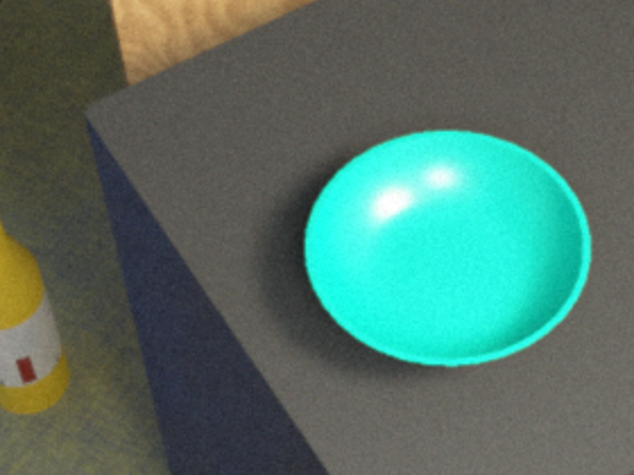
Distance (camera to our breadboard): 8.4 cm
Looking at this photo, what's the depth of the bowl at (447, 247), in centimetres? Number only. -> 88.4
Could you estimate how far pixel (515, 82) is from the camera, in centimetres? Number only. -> 94.7
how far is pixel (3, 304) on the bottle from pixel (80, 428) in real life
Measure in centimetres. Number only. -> 14.7
